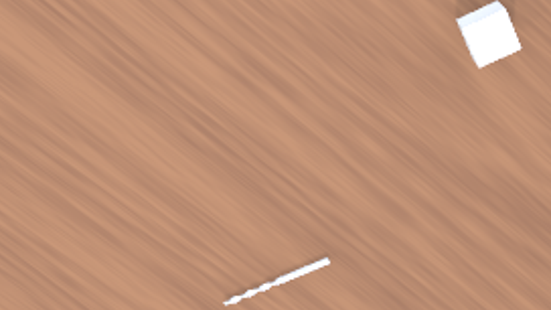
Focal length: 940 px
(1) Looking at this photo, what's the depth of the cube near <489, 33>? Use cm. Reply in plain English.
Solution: The distance from the camera to the cube near <489, 33> is 39 cm.
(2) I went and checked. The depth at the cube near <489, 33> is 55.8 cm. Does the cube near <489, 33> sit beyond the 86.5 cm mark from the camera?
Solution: nope
